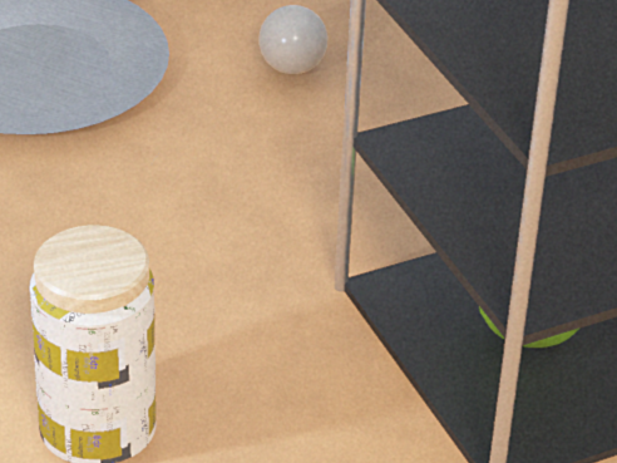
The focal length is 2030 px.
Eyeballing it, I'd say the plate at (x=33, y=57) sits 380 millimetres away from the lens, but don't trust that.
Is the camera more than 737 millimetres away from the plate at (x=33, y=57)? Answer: Yes
